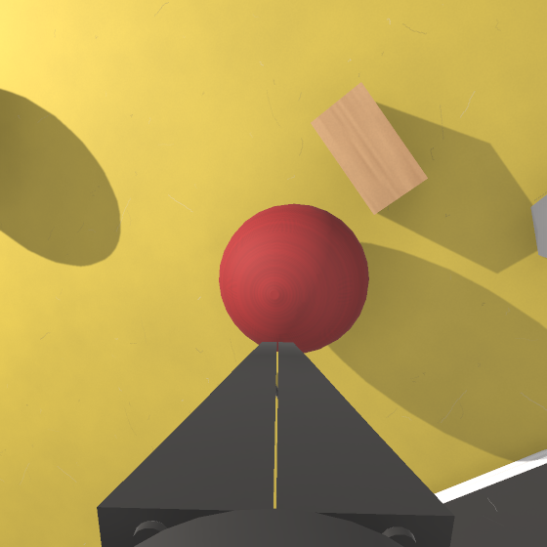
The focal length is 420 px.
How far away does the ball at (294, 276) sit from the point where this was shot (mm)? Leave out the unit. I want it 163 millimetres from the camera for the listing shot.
155
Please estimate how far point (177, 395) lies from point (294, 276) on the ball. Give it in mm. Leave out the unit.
141
